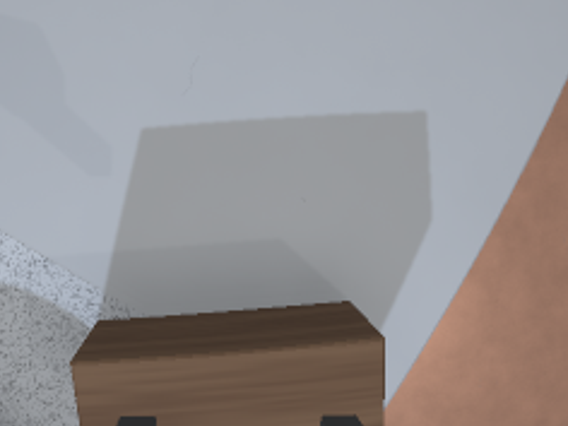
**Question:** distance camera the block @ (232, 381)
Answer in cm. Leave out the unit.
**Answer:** 23.4

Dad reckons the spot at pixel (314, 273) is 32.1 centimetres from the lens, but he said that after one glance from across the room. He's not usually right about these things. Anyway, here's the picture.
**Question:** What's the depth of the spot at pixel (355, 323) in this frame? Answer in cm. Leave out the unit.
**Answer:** 26.3

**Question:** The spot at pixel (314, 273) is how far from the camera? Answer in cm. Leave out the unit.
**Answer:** 30.2

